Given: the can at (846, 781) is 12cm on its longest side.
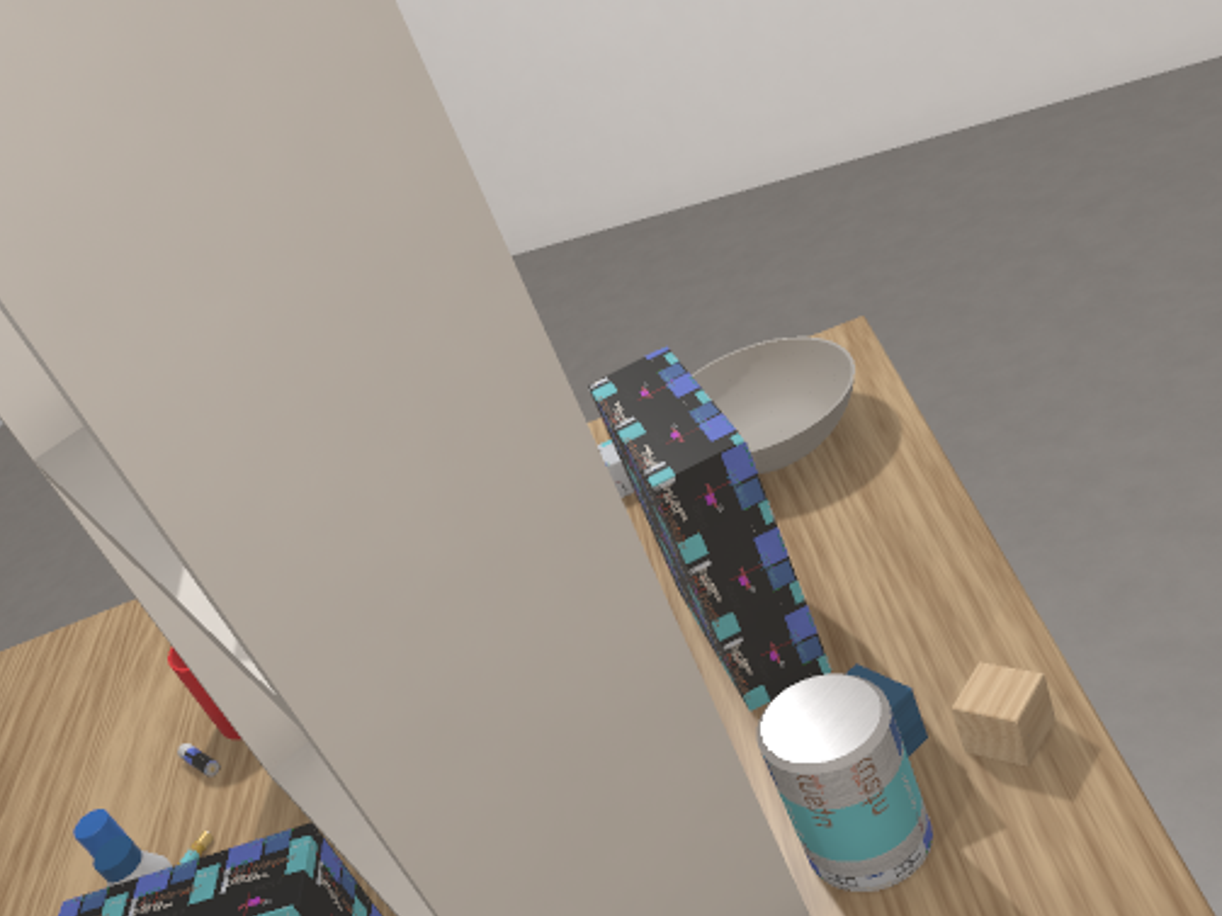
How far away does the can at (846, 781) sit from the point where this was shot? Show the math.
Actual size = 12.0 cm (given)
Edges: (807, 679), (881, 887)
Apparent size = √((881 - 807)² + (887 - 679)²) = 221 px
Focal length ≈ 1310 px
Distance = focal length · actual size / apparent size = 1310 · 12.0 / 221 = 71.1 cm
